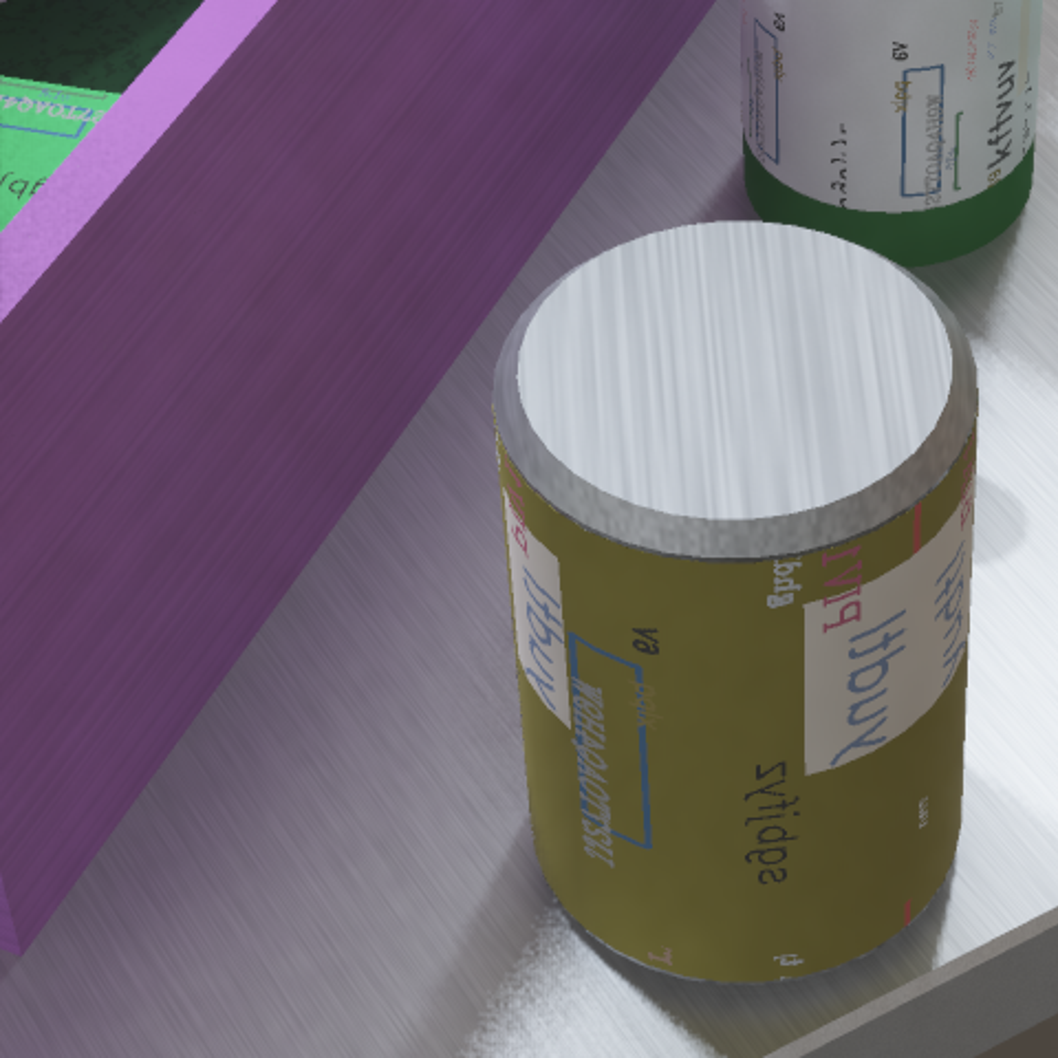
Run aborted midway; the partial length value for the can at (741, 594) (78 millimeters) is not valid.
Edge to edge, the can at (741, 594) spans 71 millimeters.
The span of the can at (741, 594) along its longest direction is 126 millimeters.
